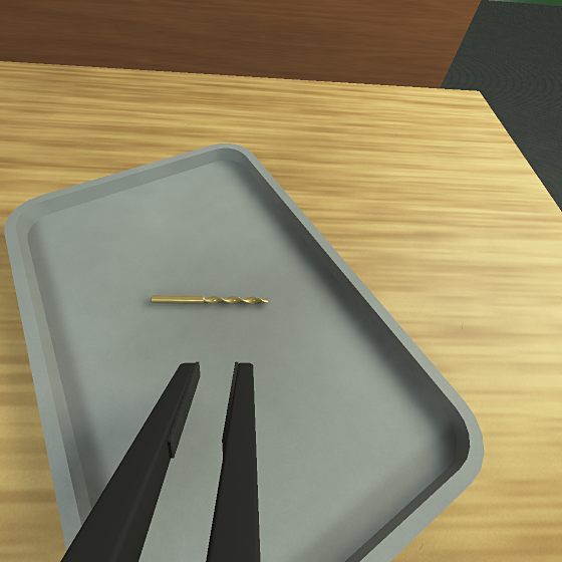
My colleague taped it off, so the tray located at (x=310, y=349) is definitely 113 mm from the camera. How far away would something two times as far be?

That comes to 226 mm.

